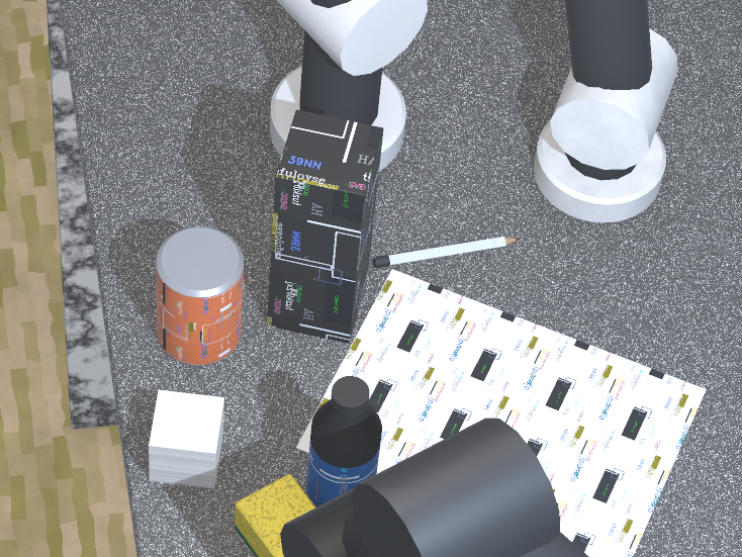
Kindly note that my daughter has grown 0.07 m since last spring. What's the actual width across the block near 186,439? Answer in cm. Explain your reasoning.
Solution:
Depth ≈ 214.8 cm
Edge pixels: (151, 435), (220, 443)
Apparent span = √((220 - 151)² + (443 - 435)²) = 69 px
Focal length ≈ 2590 px
Real span = depth × apparent span / focal length = 214.8 × 69 / 2590 = 5.7 cm
